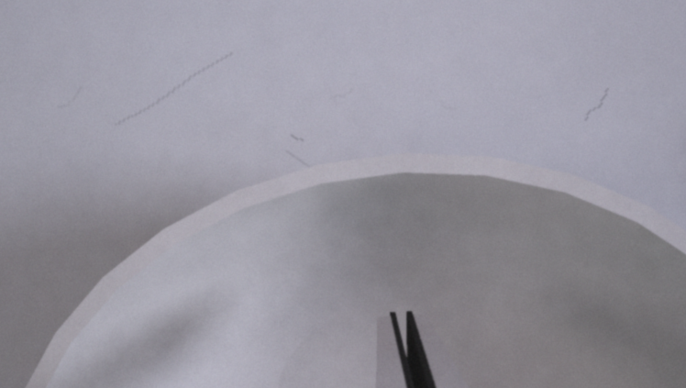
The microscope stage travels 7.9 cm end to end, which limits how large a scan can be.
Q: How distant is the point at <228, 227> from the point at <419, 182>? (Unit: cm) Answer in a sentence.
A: The point at <419, 182> and the point at <228, 227> are 3.4 cm apart.
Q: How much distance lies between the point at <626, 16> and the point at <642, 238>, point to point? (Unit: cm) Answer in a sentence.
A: The straight-line distance between the point at <626, 16> and the point at <642, 238> is 6.2 cm.
